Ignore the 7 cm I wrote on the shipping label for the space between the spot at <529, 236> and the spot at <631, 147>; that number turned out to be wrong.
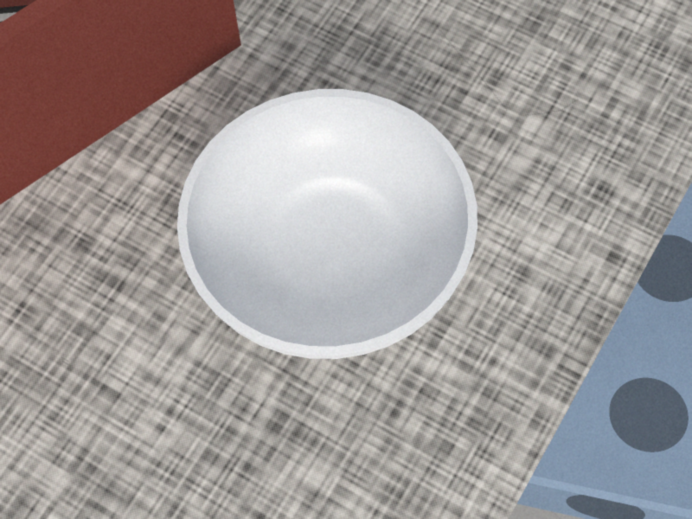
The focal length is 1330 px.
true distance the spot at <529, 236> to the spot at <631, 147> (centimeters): 5
